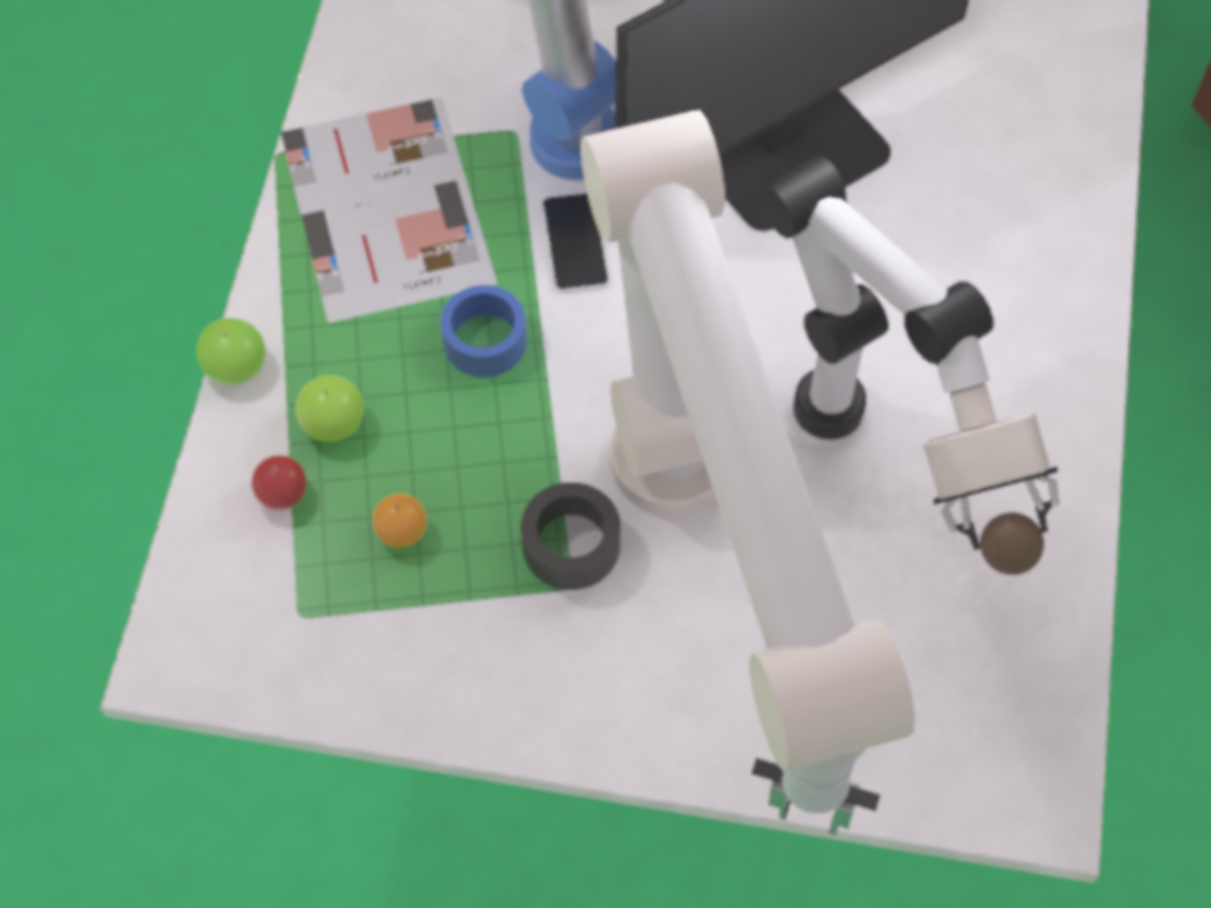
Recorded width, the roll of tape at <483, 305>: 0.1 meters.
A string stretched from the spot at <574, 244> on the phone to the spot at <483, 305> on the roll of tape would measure 0.15 meters.
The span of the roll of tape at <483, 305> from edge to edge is 0.1 meters.
